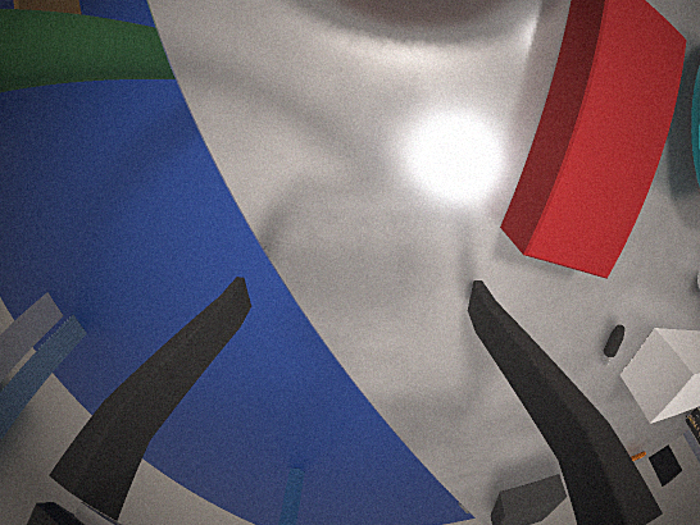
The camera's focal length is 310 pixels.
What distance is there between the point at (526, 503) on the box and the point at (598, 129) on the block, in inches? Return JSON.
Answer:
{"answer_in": 16}
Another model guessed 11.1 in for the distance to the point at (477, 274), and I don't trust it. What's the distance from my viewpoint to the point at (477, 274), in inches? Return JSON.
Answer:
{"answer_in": 5.2}
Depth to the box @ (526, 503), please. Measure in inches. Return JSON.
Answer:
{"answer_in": 9.8}
